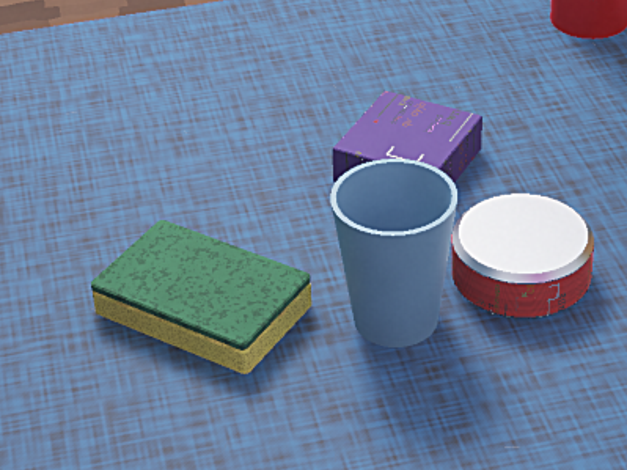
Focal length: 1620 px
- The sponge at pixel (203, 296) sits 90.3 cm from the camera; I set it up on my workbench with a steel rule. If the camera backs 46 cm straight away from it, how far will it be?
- 136.3 cm
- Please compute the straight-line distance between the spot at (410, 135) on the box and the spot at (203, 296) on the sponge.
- 19 cm
